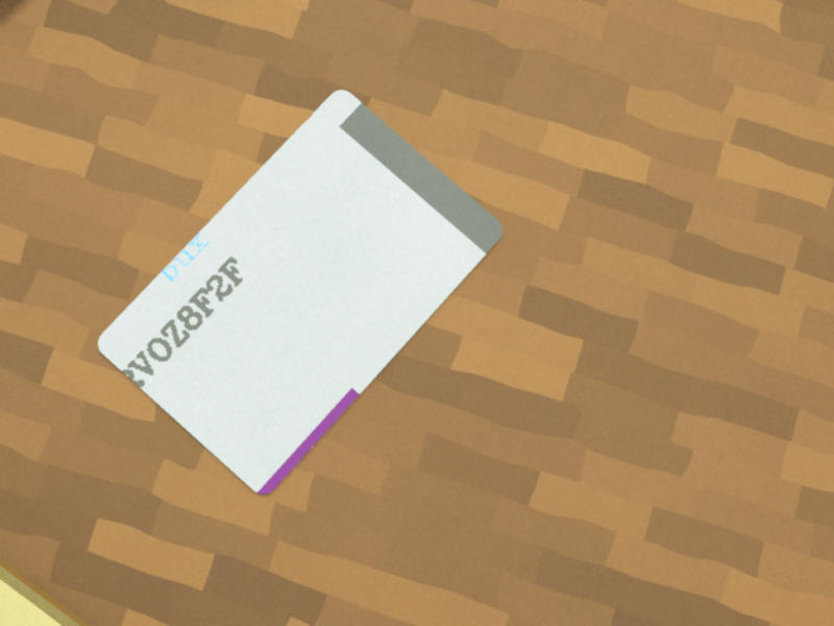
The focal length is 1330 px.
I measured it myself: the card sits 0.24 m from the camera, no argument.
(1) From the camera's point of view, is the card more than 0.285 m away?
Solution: No.
